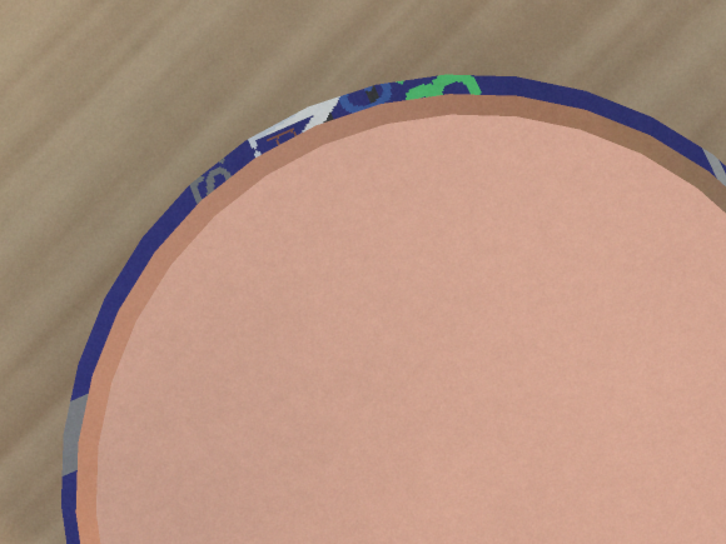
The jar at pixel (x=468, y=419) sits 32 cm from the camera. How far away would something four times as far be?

It works out to 128 cm.

